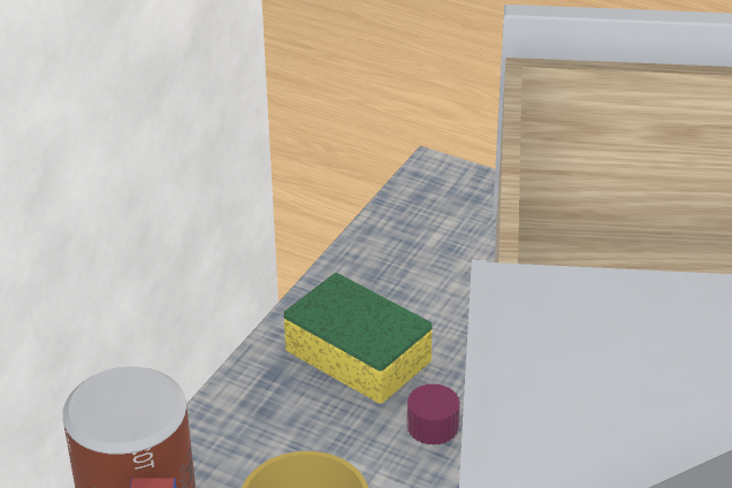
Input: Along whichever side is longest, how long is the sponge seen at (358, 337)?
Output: About 10 cm.
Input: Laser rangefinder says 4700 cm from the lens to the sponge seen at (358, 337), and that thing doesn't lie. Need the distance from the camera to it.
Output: That 4700 cm doesn't fit this picture. I'd estimate 111.1 cm.
